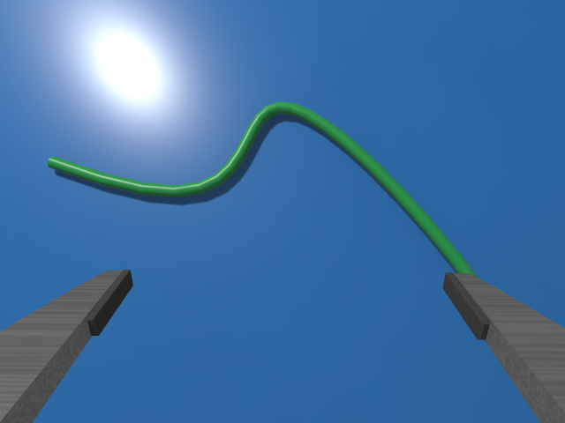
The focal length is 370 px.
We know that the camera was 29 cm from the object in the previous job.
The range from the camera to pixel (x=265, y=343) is 18 cm.
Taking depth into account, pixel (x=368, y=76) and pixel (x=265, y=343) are 15 cm apart.
